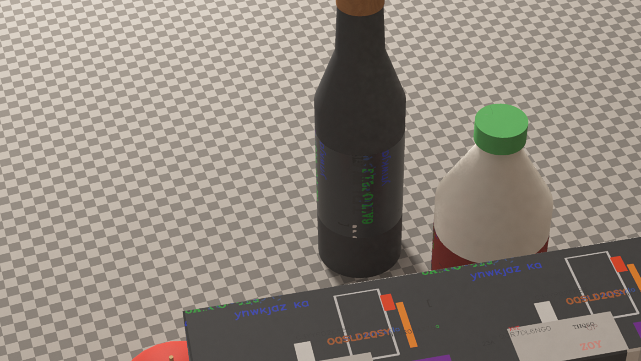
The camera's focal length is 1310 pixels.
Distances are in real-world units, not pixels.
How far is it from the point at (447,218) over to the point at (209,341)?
0.312 m
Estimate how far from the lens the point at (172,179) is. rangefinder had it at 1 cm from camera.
I think there's been a mix-up: it looks like 1.007 m, not 1 cm.
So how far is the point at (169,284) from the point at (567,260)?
0.468 m
